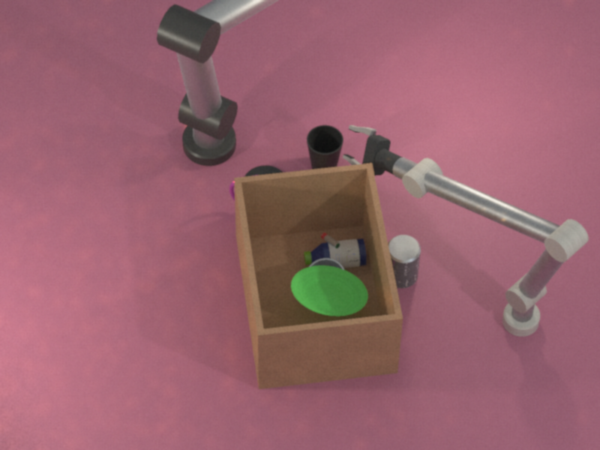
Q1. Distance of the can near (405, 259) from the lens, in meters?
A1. 4.35

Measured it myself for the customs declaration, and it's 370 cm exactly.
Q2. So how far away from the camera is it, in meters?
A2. 3.7

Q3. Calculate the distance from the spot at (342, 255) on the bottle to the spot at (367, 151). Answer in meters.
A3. 0.2

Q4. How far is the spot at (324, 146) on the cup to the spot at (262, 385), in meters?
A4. 0.54

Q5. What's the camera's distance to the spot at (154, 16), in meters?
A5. 4.15

